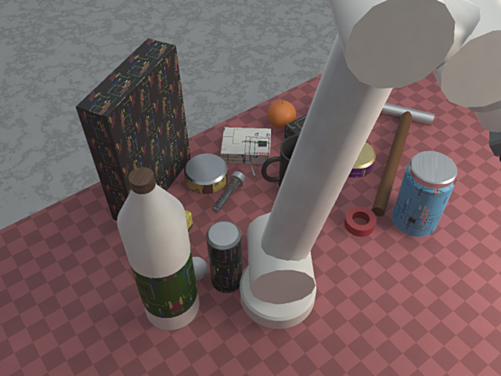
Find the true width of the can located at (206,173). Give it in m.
Approx. 0.083 m.
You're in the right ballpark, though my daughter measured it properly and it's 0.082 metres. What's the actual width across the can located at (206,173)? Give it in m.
0.082 m.
